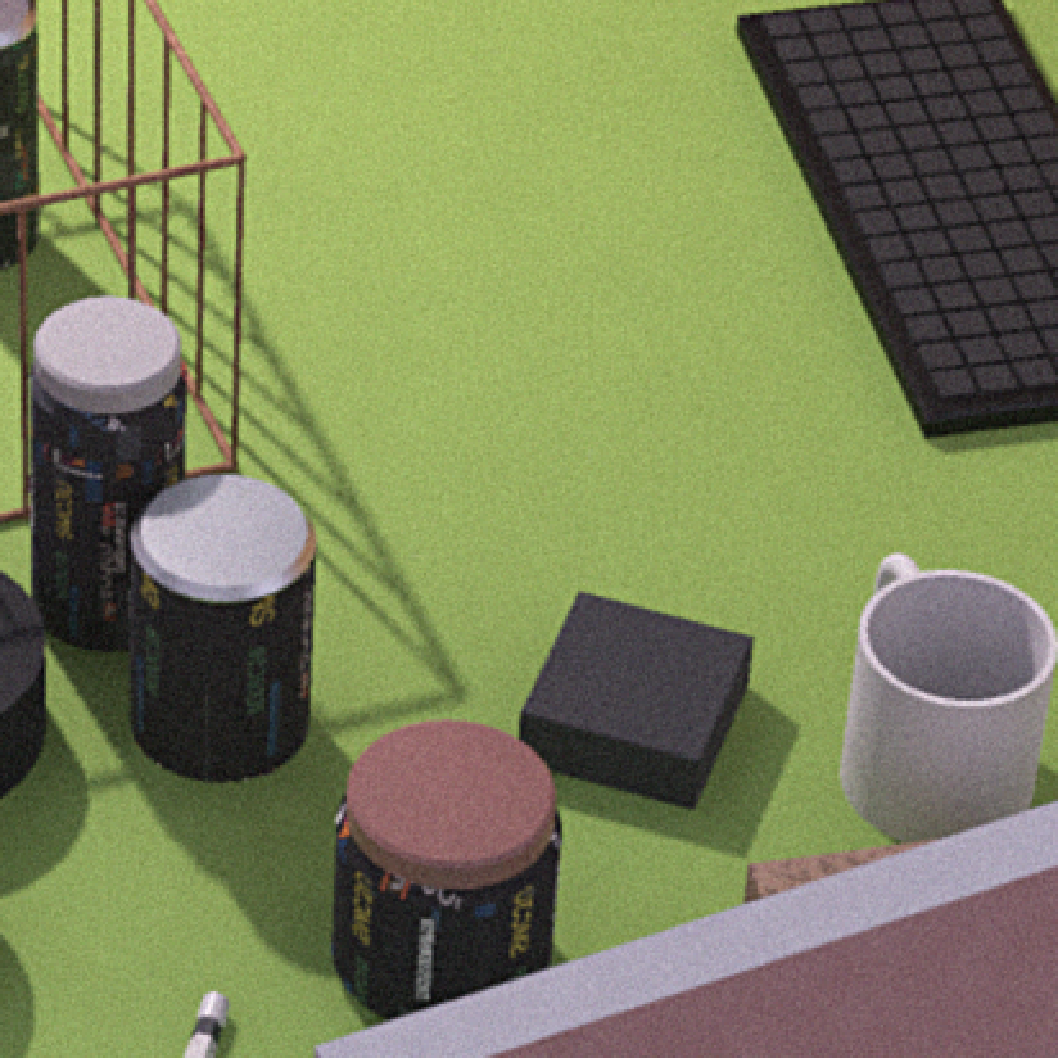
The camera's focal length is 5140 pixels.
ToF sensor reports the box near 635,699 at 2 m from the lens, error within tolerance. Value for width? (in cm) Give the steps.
Depth = 200.0 cm (your figure)
Edges: (539, 673), (730, 725)
Size in pixels = √((730 - 539)² + (725 - 673)²) = 198 px
Actual size = depth · size in pixels / focal length = 200.0 · 198 / 5140 = 7.7 cm
